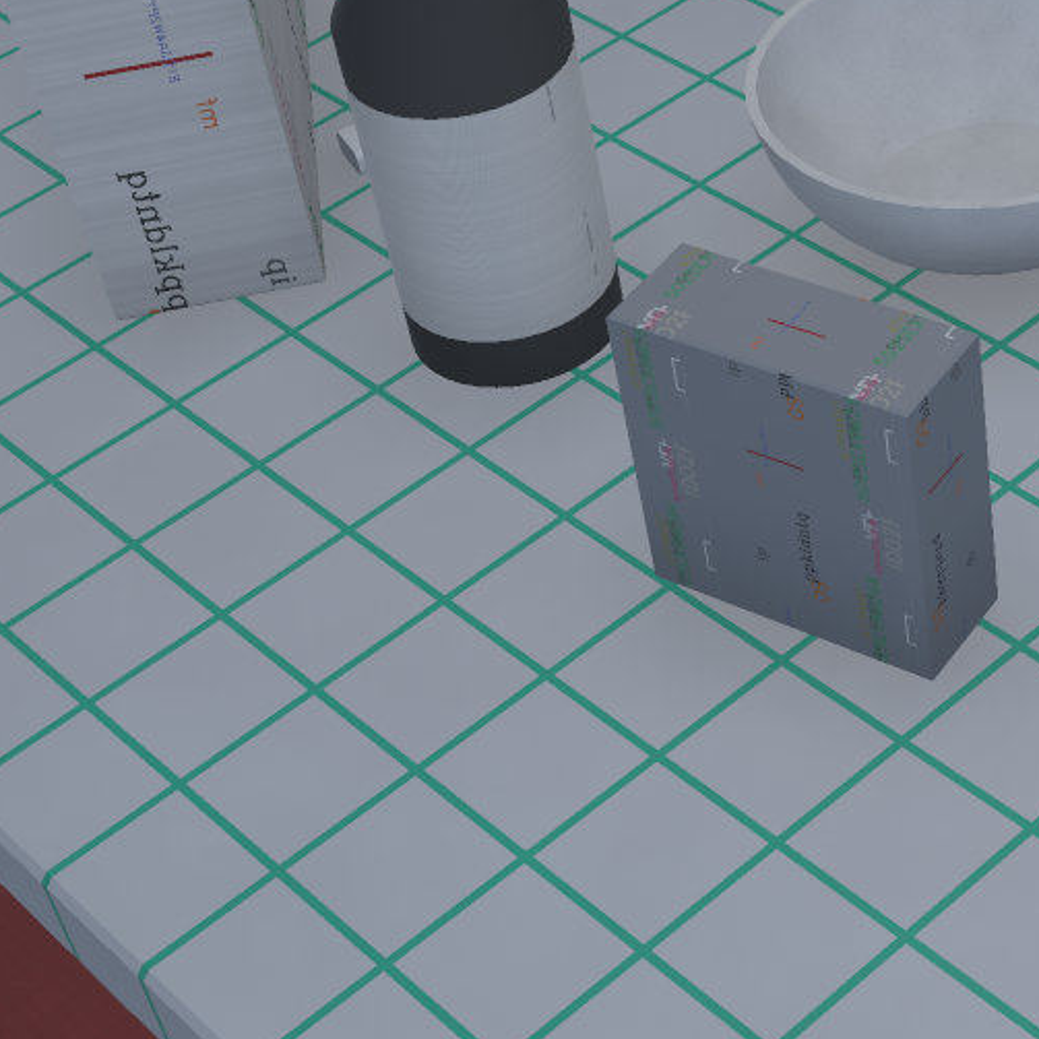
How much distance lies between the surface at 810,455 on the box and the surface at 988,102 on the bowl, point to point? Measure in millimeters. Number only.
210

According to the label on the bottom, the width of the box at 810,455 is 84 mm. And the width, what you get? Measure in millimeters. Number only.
84

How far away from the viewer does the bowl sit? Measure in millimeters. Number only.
727

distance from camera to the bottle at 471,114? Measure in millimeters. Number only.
614

